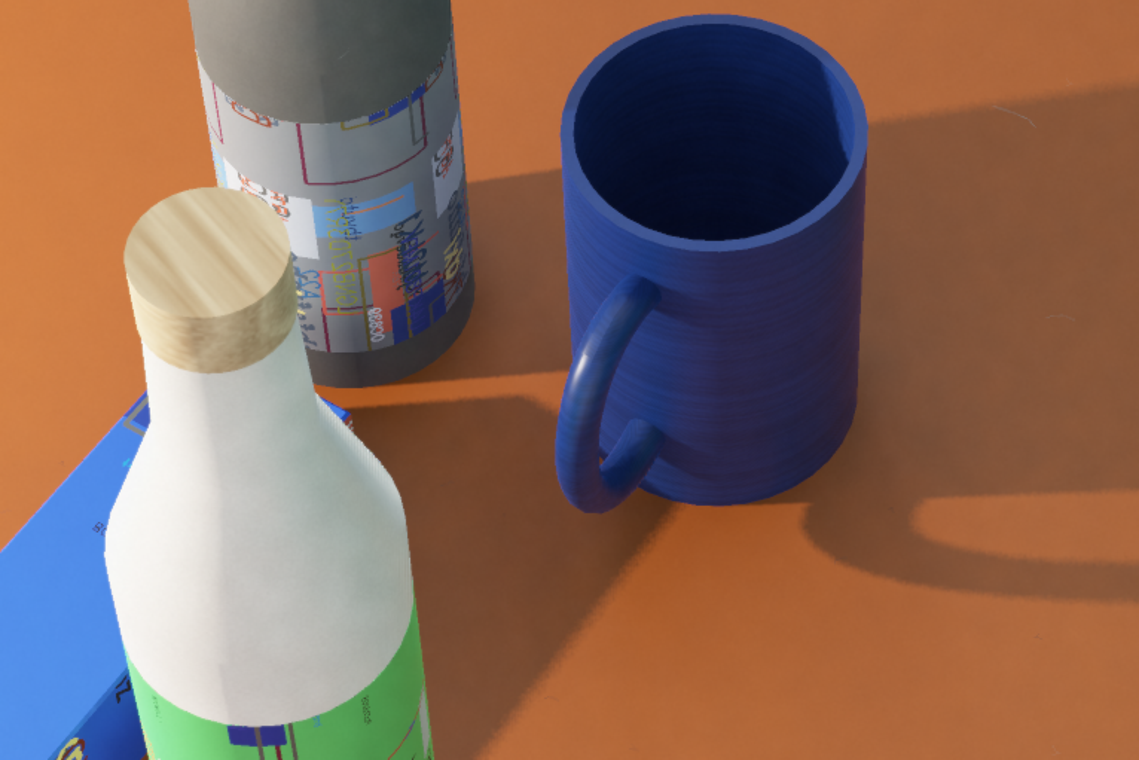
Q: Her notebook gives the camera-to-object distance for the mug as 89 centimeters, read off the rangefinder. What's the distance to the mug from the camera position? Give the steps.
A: Depth ≈ 89.0 cm, as given
No estimate is needed, so the answer is 89.0 cm.
